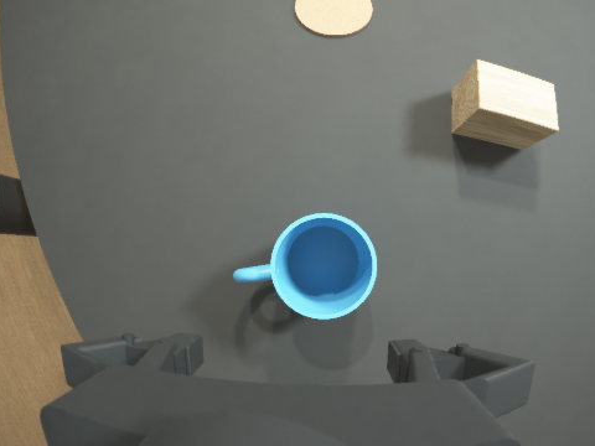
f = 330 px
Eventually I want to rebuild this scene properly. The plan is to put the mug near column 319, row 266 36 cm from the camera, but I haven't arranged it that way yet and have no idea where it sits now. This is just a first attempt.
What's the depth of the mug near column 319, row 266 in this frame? approximately 30.9 cm
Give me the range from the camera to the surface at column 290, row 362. approximately 30.8 cm
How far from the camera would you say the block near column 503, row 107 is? approximately 24.3 cm
